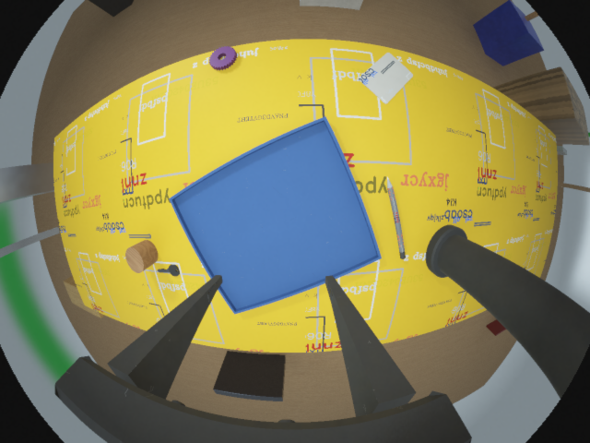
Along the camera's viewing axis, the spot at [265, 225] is 26.5 centimetres out.
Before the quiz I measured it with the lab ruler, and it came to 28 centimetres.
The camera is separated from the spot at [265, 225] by 28 centimetres.
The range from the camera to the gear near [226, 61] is 21.9 centimetres.
